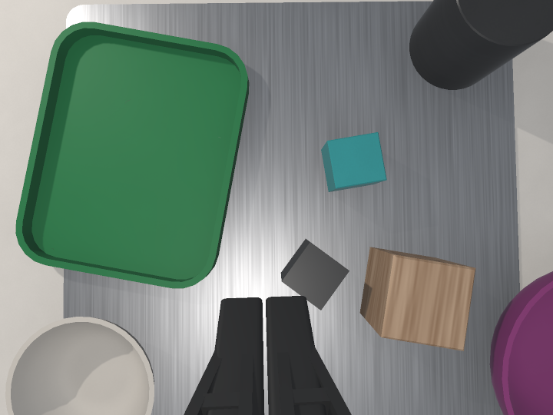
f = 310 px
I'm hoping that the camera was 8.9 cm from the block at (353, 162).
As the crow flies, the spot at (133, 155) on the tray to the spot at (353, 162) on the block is 14.1 cm.
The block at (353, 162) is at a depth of 18 cm.
